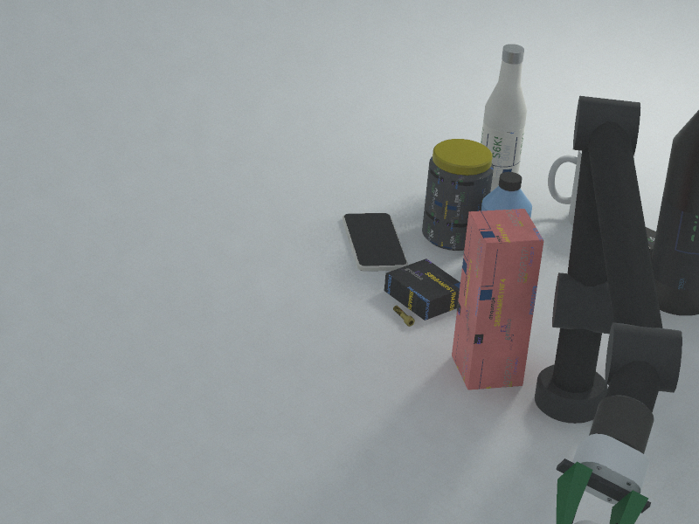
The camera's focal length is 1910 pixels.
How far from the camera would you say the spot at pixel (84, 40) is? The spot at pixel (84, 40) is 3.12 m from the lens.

3.12 m

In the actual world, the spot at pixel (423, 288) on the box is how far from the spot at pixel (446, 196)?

0.16 m

